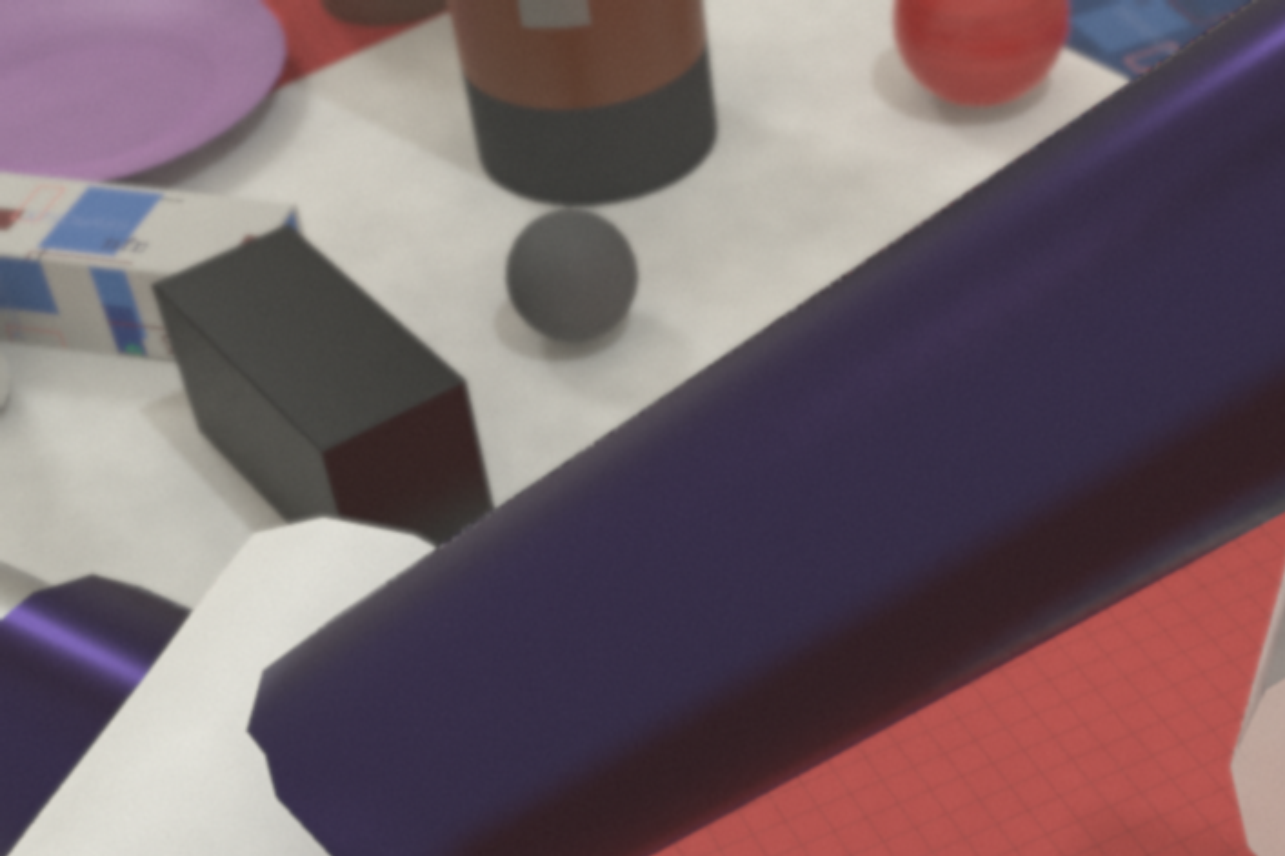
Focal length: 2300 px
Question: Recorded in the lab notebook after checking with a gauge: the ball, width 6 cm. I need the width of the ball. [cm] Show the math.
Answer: True size = 6.0 cm (as stated)
So the width is 6.0 cm.
